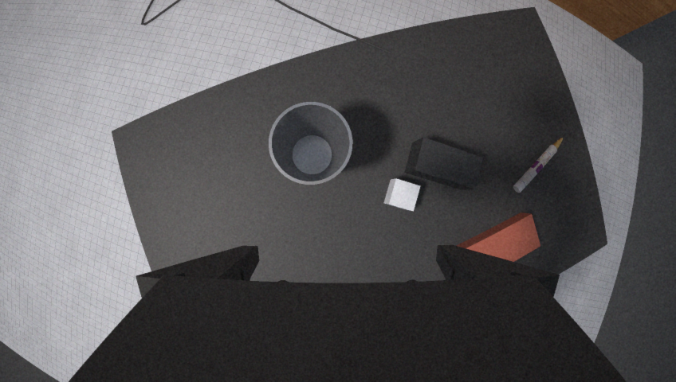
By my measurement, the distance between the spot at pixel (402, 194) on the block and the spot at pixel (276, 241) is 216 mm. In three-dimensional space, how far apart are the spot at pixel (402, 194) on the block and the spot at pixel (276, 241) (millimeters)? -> 216
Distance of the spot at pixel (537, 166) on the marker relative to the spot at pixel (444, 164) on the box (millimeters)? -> 218
